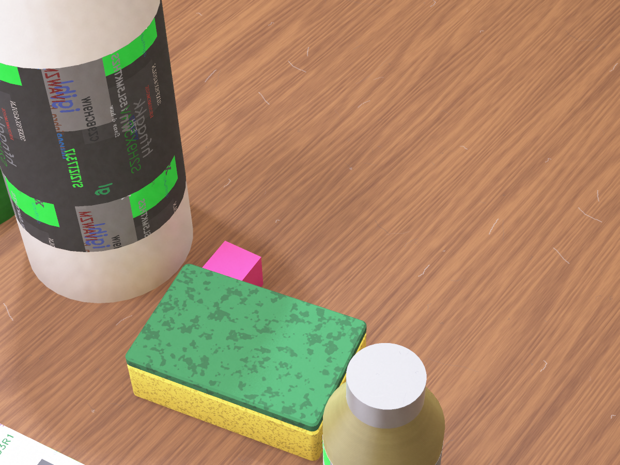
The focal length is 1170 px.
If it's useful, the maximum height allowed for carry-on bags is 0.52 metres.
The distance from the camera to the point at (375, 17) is 0.74 metres.
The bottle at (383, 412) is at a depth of 0.43 metres.
